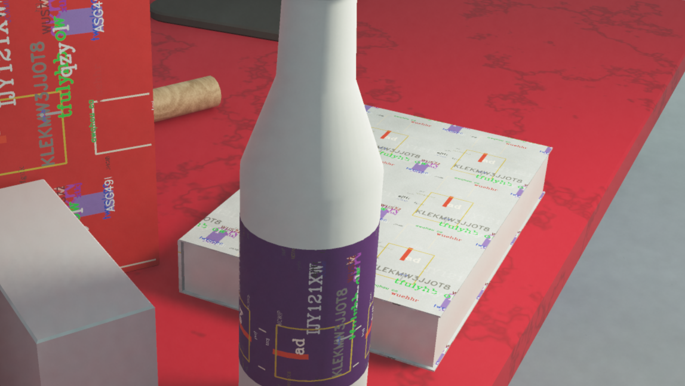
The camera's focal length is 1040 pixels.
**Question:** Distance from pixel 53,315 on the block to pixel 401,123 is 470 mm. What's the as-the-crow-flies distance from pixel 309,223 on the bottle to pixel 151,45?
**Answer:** 771 mm

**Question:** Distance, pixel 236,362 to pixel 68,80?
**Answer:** 232 mm

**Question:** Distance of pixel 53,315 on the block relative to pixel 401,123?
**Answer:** 470 mm

